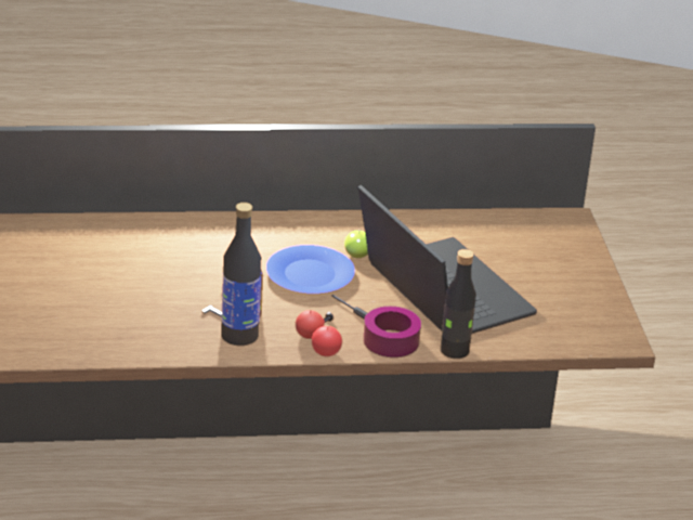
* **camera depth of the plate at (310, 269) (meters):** 3.94
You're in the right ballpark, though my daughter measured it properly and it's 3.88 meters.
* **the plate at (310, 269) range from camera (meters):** 3.88
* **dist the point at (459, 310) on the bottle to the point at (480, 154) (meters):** 0.67
